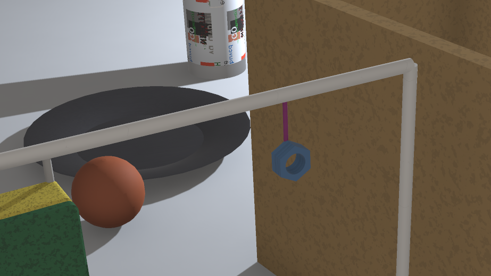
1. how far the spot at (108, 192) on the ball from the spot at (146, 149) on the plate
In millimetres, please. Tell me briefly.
Just about 154 millimetres.
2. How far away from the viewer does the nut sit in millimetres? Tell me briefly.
Roughly 458 millimetres.
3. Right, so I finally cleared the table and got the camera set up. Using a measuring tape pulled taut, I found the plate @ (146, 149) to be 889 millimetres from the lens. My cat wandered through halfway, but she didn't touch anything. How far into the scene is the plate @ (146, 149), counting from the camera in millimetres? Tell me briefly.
The depth is 889 millimetres.
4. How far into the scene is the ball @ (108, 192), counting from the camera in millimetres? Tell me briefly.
740 millimetres.
